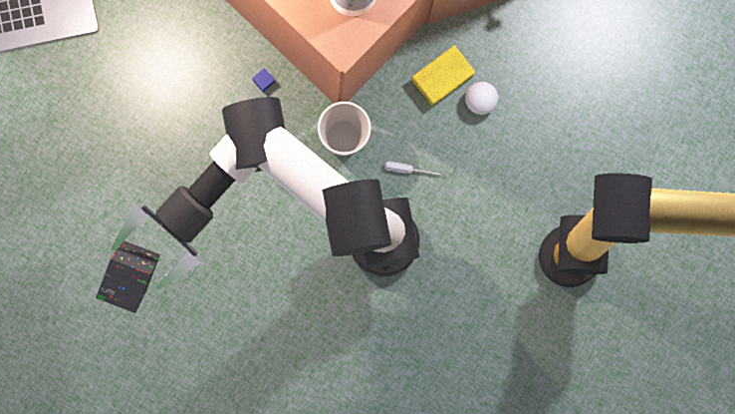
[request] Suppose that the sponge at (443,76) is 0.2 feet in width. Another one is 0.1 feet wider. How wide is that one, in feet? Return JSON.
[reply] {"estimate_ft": 0.3}
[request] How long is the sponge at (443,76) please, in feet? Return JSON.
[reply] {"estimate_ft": 0.3}
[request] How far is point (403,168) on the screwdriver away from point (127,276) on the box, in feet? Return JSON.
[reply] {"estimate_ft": 2}
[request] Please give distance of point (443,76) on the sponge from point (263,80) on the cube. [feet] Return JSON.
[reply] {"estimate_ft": 1}
